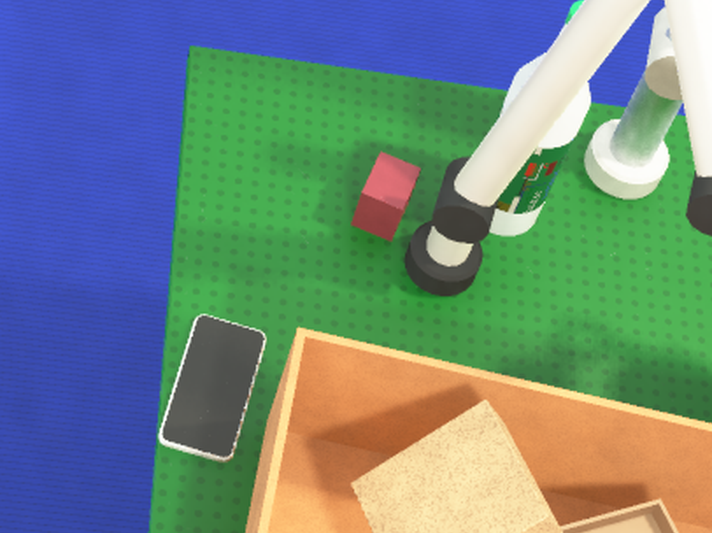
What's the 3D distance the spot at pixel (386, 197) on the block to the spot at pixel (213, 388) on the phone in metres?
Around 0.26 m

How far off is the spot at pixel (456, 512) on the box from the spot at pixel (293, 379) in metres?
Around 0.18 m

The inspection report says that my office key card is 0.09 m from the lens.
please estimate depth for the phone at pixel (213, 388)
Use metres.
Around 1.94 m

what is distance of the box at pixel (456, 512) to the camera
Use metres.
Around 1.7 m

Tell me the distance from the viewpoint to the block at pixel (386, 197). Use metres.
Around 2.04 m

